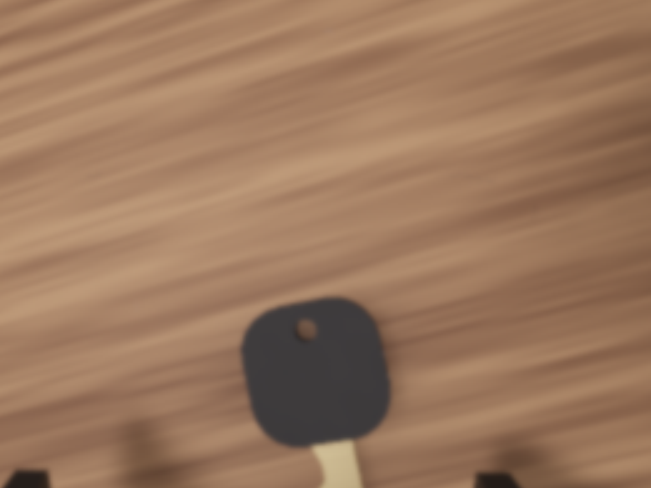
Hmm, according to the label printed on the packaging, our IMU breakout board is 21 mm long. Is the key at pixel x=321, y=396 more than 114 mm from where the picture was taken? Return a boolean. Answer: true
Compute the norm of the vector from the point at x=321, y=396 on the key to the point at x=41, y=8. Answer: 96 mm
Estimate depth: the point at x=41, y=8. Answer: 152 mm
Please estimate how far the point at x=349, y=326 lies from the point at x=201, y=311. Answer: 29 mm
